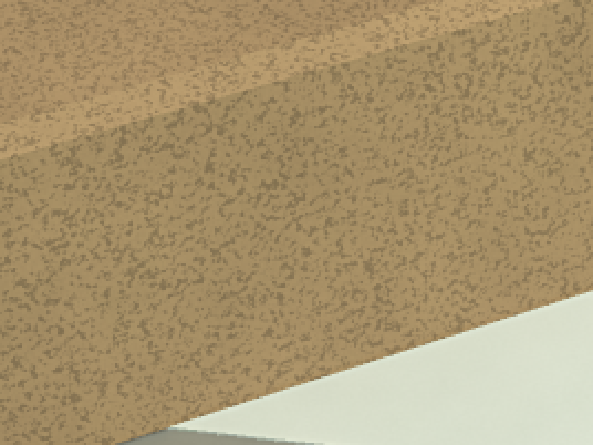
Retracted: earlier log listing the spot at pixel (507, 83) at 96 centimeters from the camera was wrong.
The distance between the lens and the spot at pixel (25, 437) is 57 centimeters.
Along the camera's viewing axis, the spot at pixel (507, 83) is 57 centimeters out.
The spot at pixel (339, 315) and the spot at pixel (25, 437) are 7 centimeters apart.
